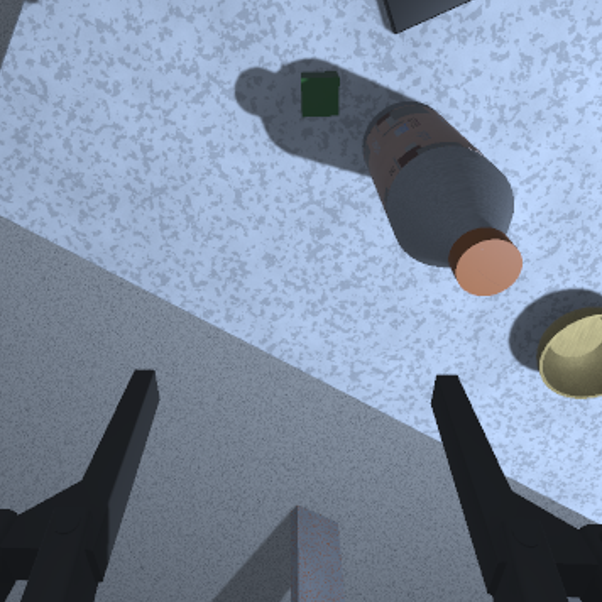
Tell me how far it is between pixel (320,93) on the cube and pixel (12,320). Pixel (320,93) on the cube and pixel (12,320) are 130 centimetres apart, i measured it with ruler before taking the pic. 130 centimetres
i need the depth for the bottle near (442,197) 27.9 centimetres
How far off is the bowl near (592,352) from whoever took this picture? 54.6 centimetres
